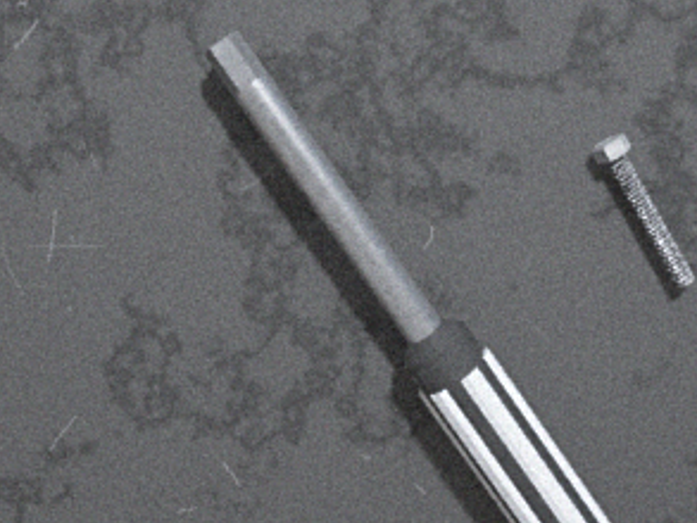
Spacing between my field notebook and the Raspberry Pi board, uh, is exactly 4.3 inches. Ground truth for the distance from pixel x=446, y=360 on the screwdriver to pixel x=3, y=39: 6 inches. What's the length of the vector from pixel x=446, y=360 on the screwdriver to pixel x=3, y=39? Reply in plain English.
6 inches, as you mentioned.
